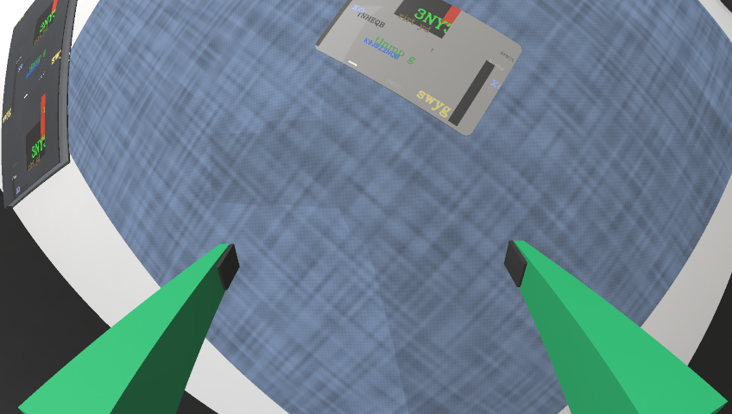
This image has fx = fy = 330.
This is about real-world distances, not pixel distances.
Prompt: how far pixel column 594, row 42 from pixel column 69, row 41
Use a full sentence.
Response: In the real scene, pixel column 594, row 42 and pixel column 69, row 41 are separated by 38.3 cm, point to point.

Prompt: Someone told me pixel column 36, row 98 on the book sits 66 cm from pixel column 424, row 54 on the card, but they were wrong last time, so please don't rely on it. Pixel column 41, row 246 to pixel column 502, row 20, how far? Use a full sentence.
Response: Measured in 3D, the distance from pixel column 41, row 246 to pixel column 502, row 20 is 39.3 cm.

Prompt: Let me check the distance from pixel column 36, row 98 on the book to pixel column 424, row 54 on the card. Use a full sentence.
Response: The segment joining pixel column 36, row 98 on the book and pixel column 424, row 54 on the card has a length of 32.4 cm.

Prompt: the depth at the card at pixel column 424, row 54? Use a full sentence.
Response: The distance from the camera to the card at pixel column 424, row 54 is 14 cm.

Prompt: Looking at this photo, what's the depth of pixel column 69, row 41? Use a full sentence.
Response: Along the camera's viewing axis, pixel column 69, row 41 is 18.3 cm out.

